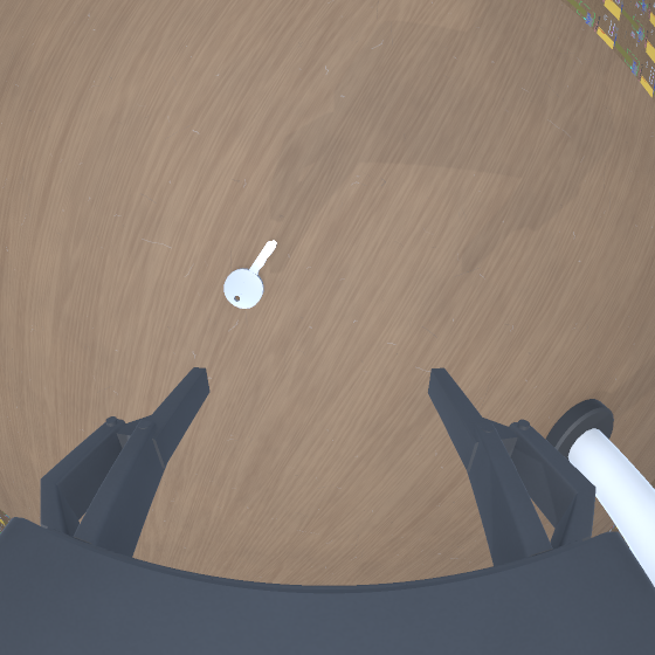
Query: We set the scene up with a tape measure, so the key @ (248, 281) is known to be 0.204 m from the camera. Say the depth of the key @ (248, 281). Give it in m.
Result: 0.204 m.
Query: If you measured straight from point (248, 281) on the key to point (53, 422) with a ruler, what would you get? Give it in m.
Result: 0.274 m.
